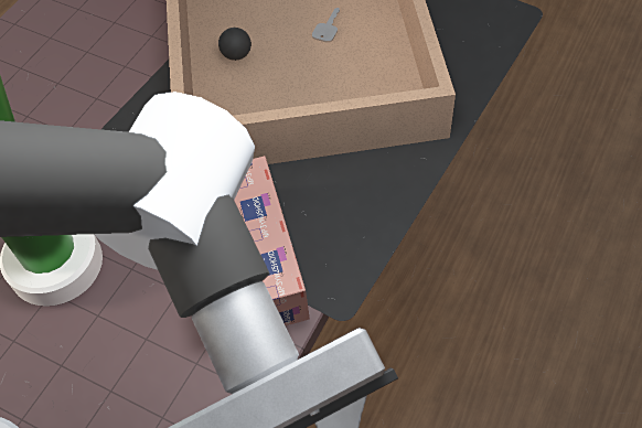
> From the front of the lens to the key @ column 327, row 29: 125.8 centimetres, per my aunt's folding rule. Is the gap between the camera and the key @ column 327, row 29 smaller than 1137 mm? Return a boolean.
False
